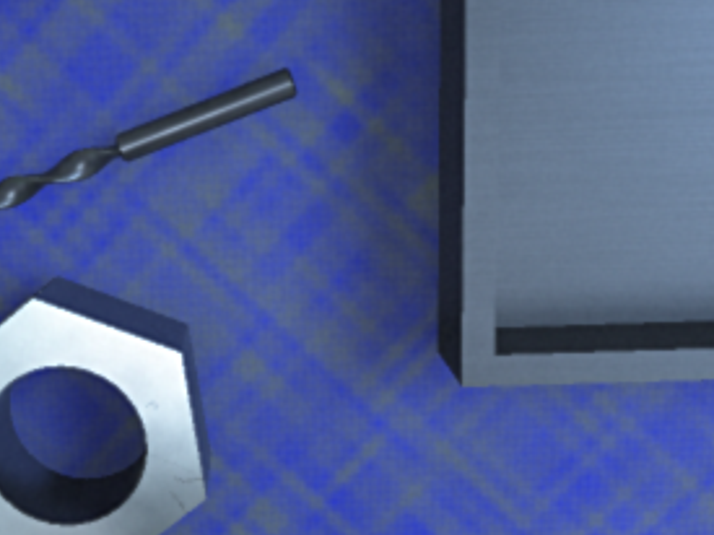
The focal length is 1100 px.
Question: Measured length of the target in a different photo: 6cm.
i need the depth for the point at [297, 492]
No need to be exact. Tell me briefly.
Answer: Measured from the camera, the point at [297, 492] is 18cm away.

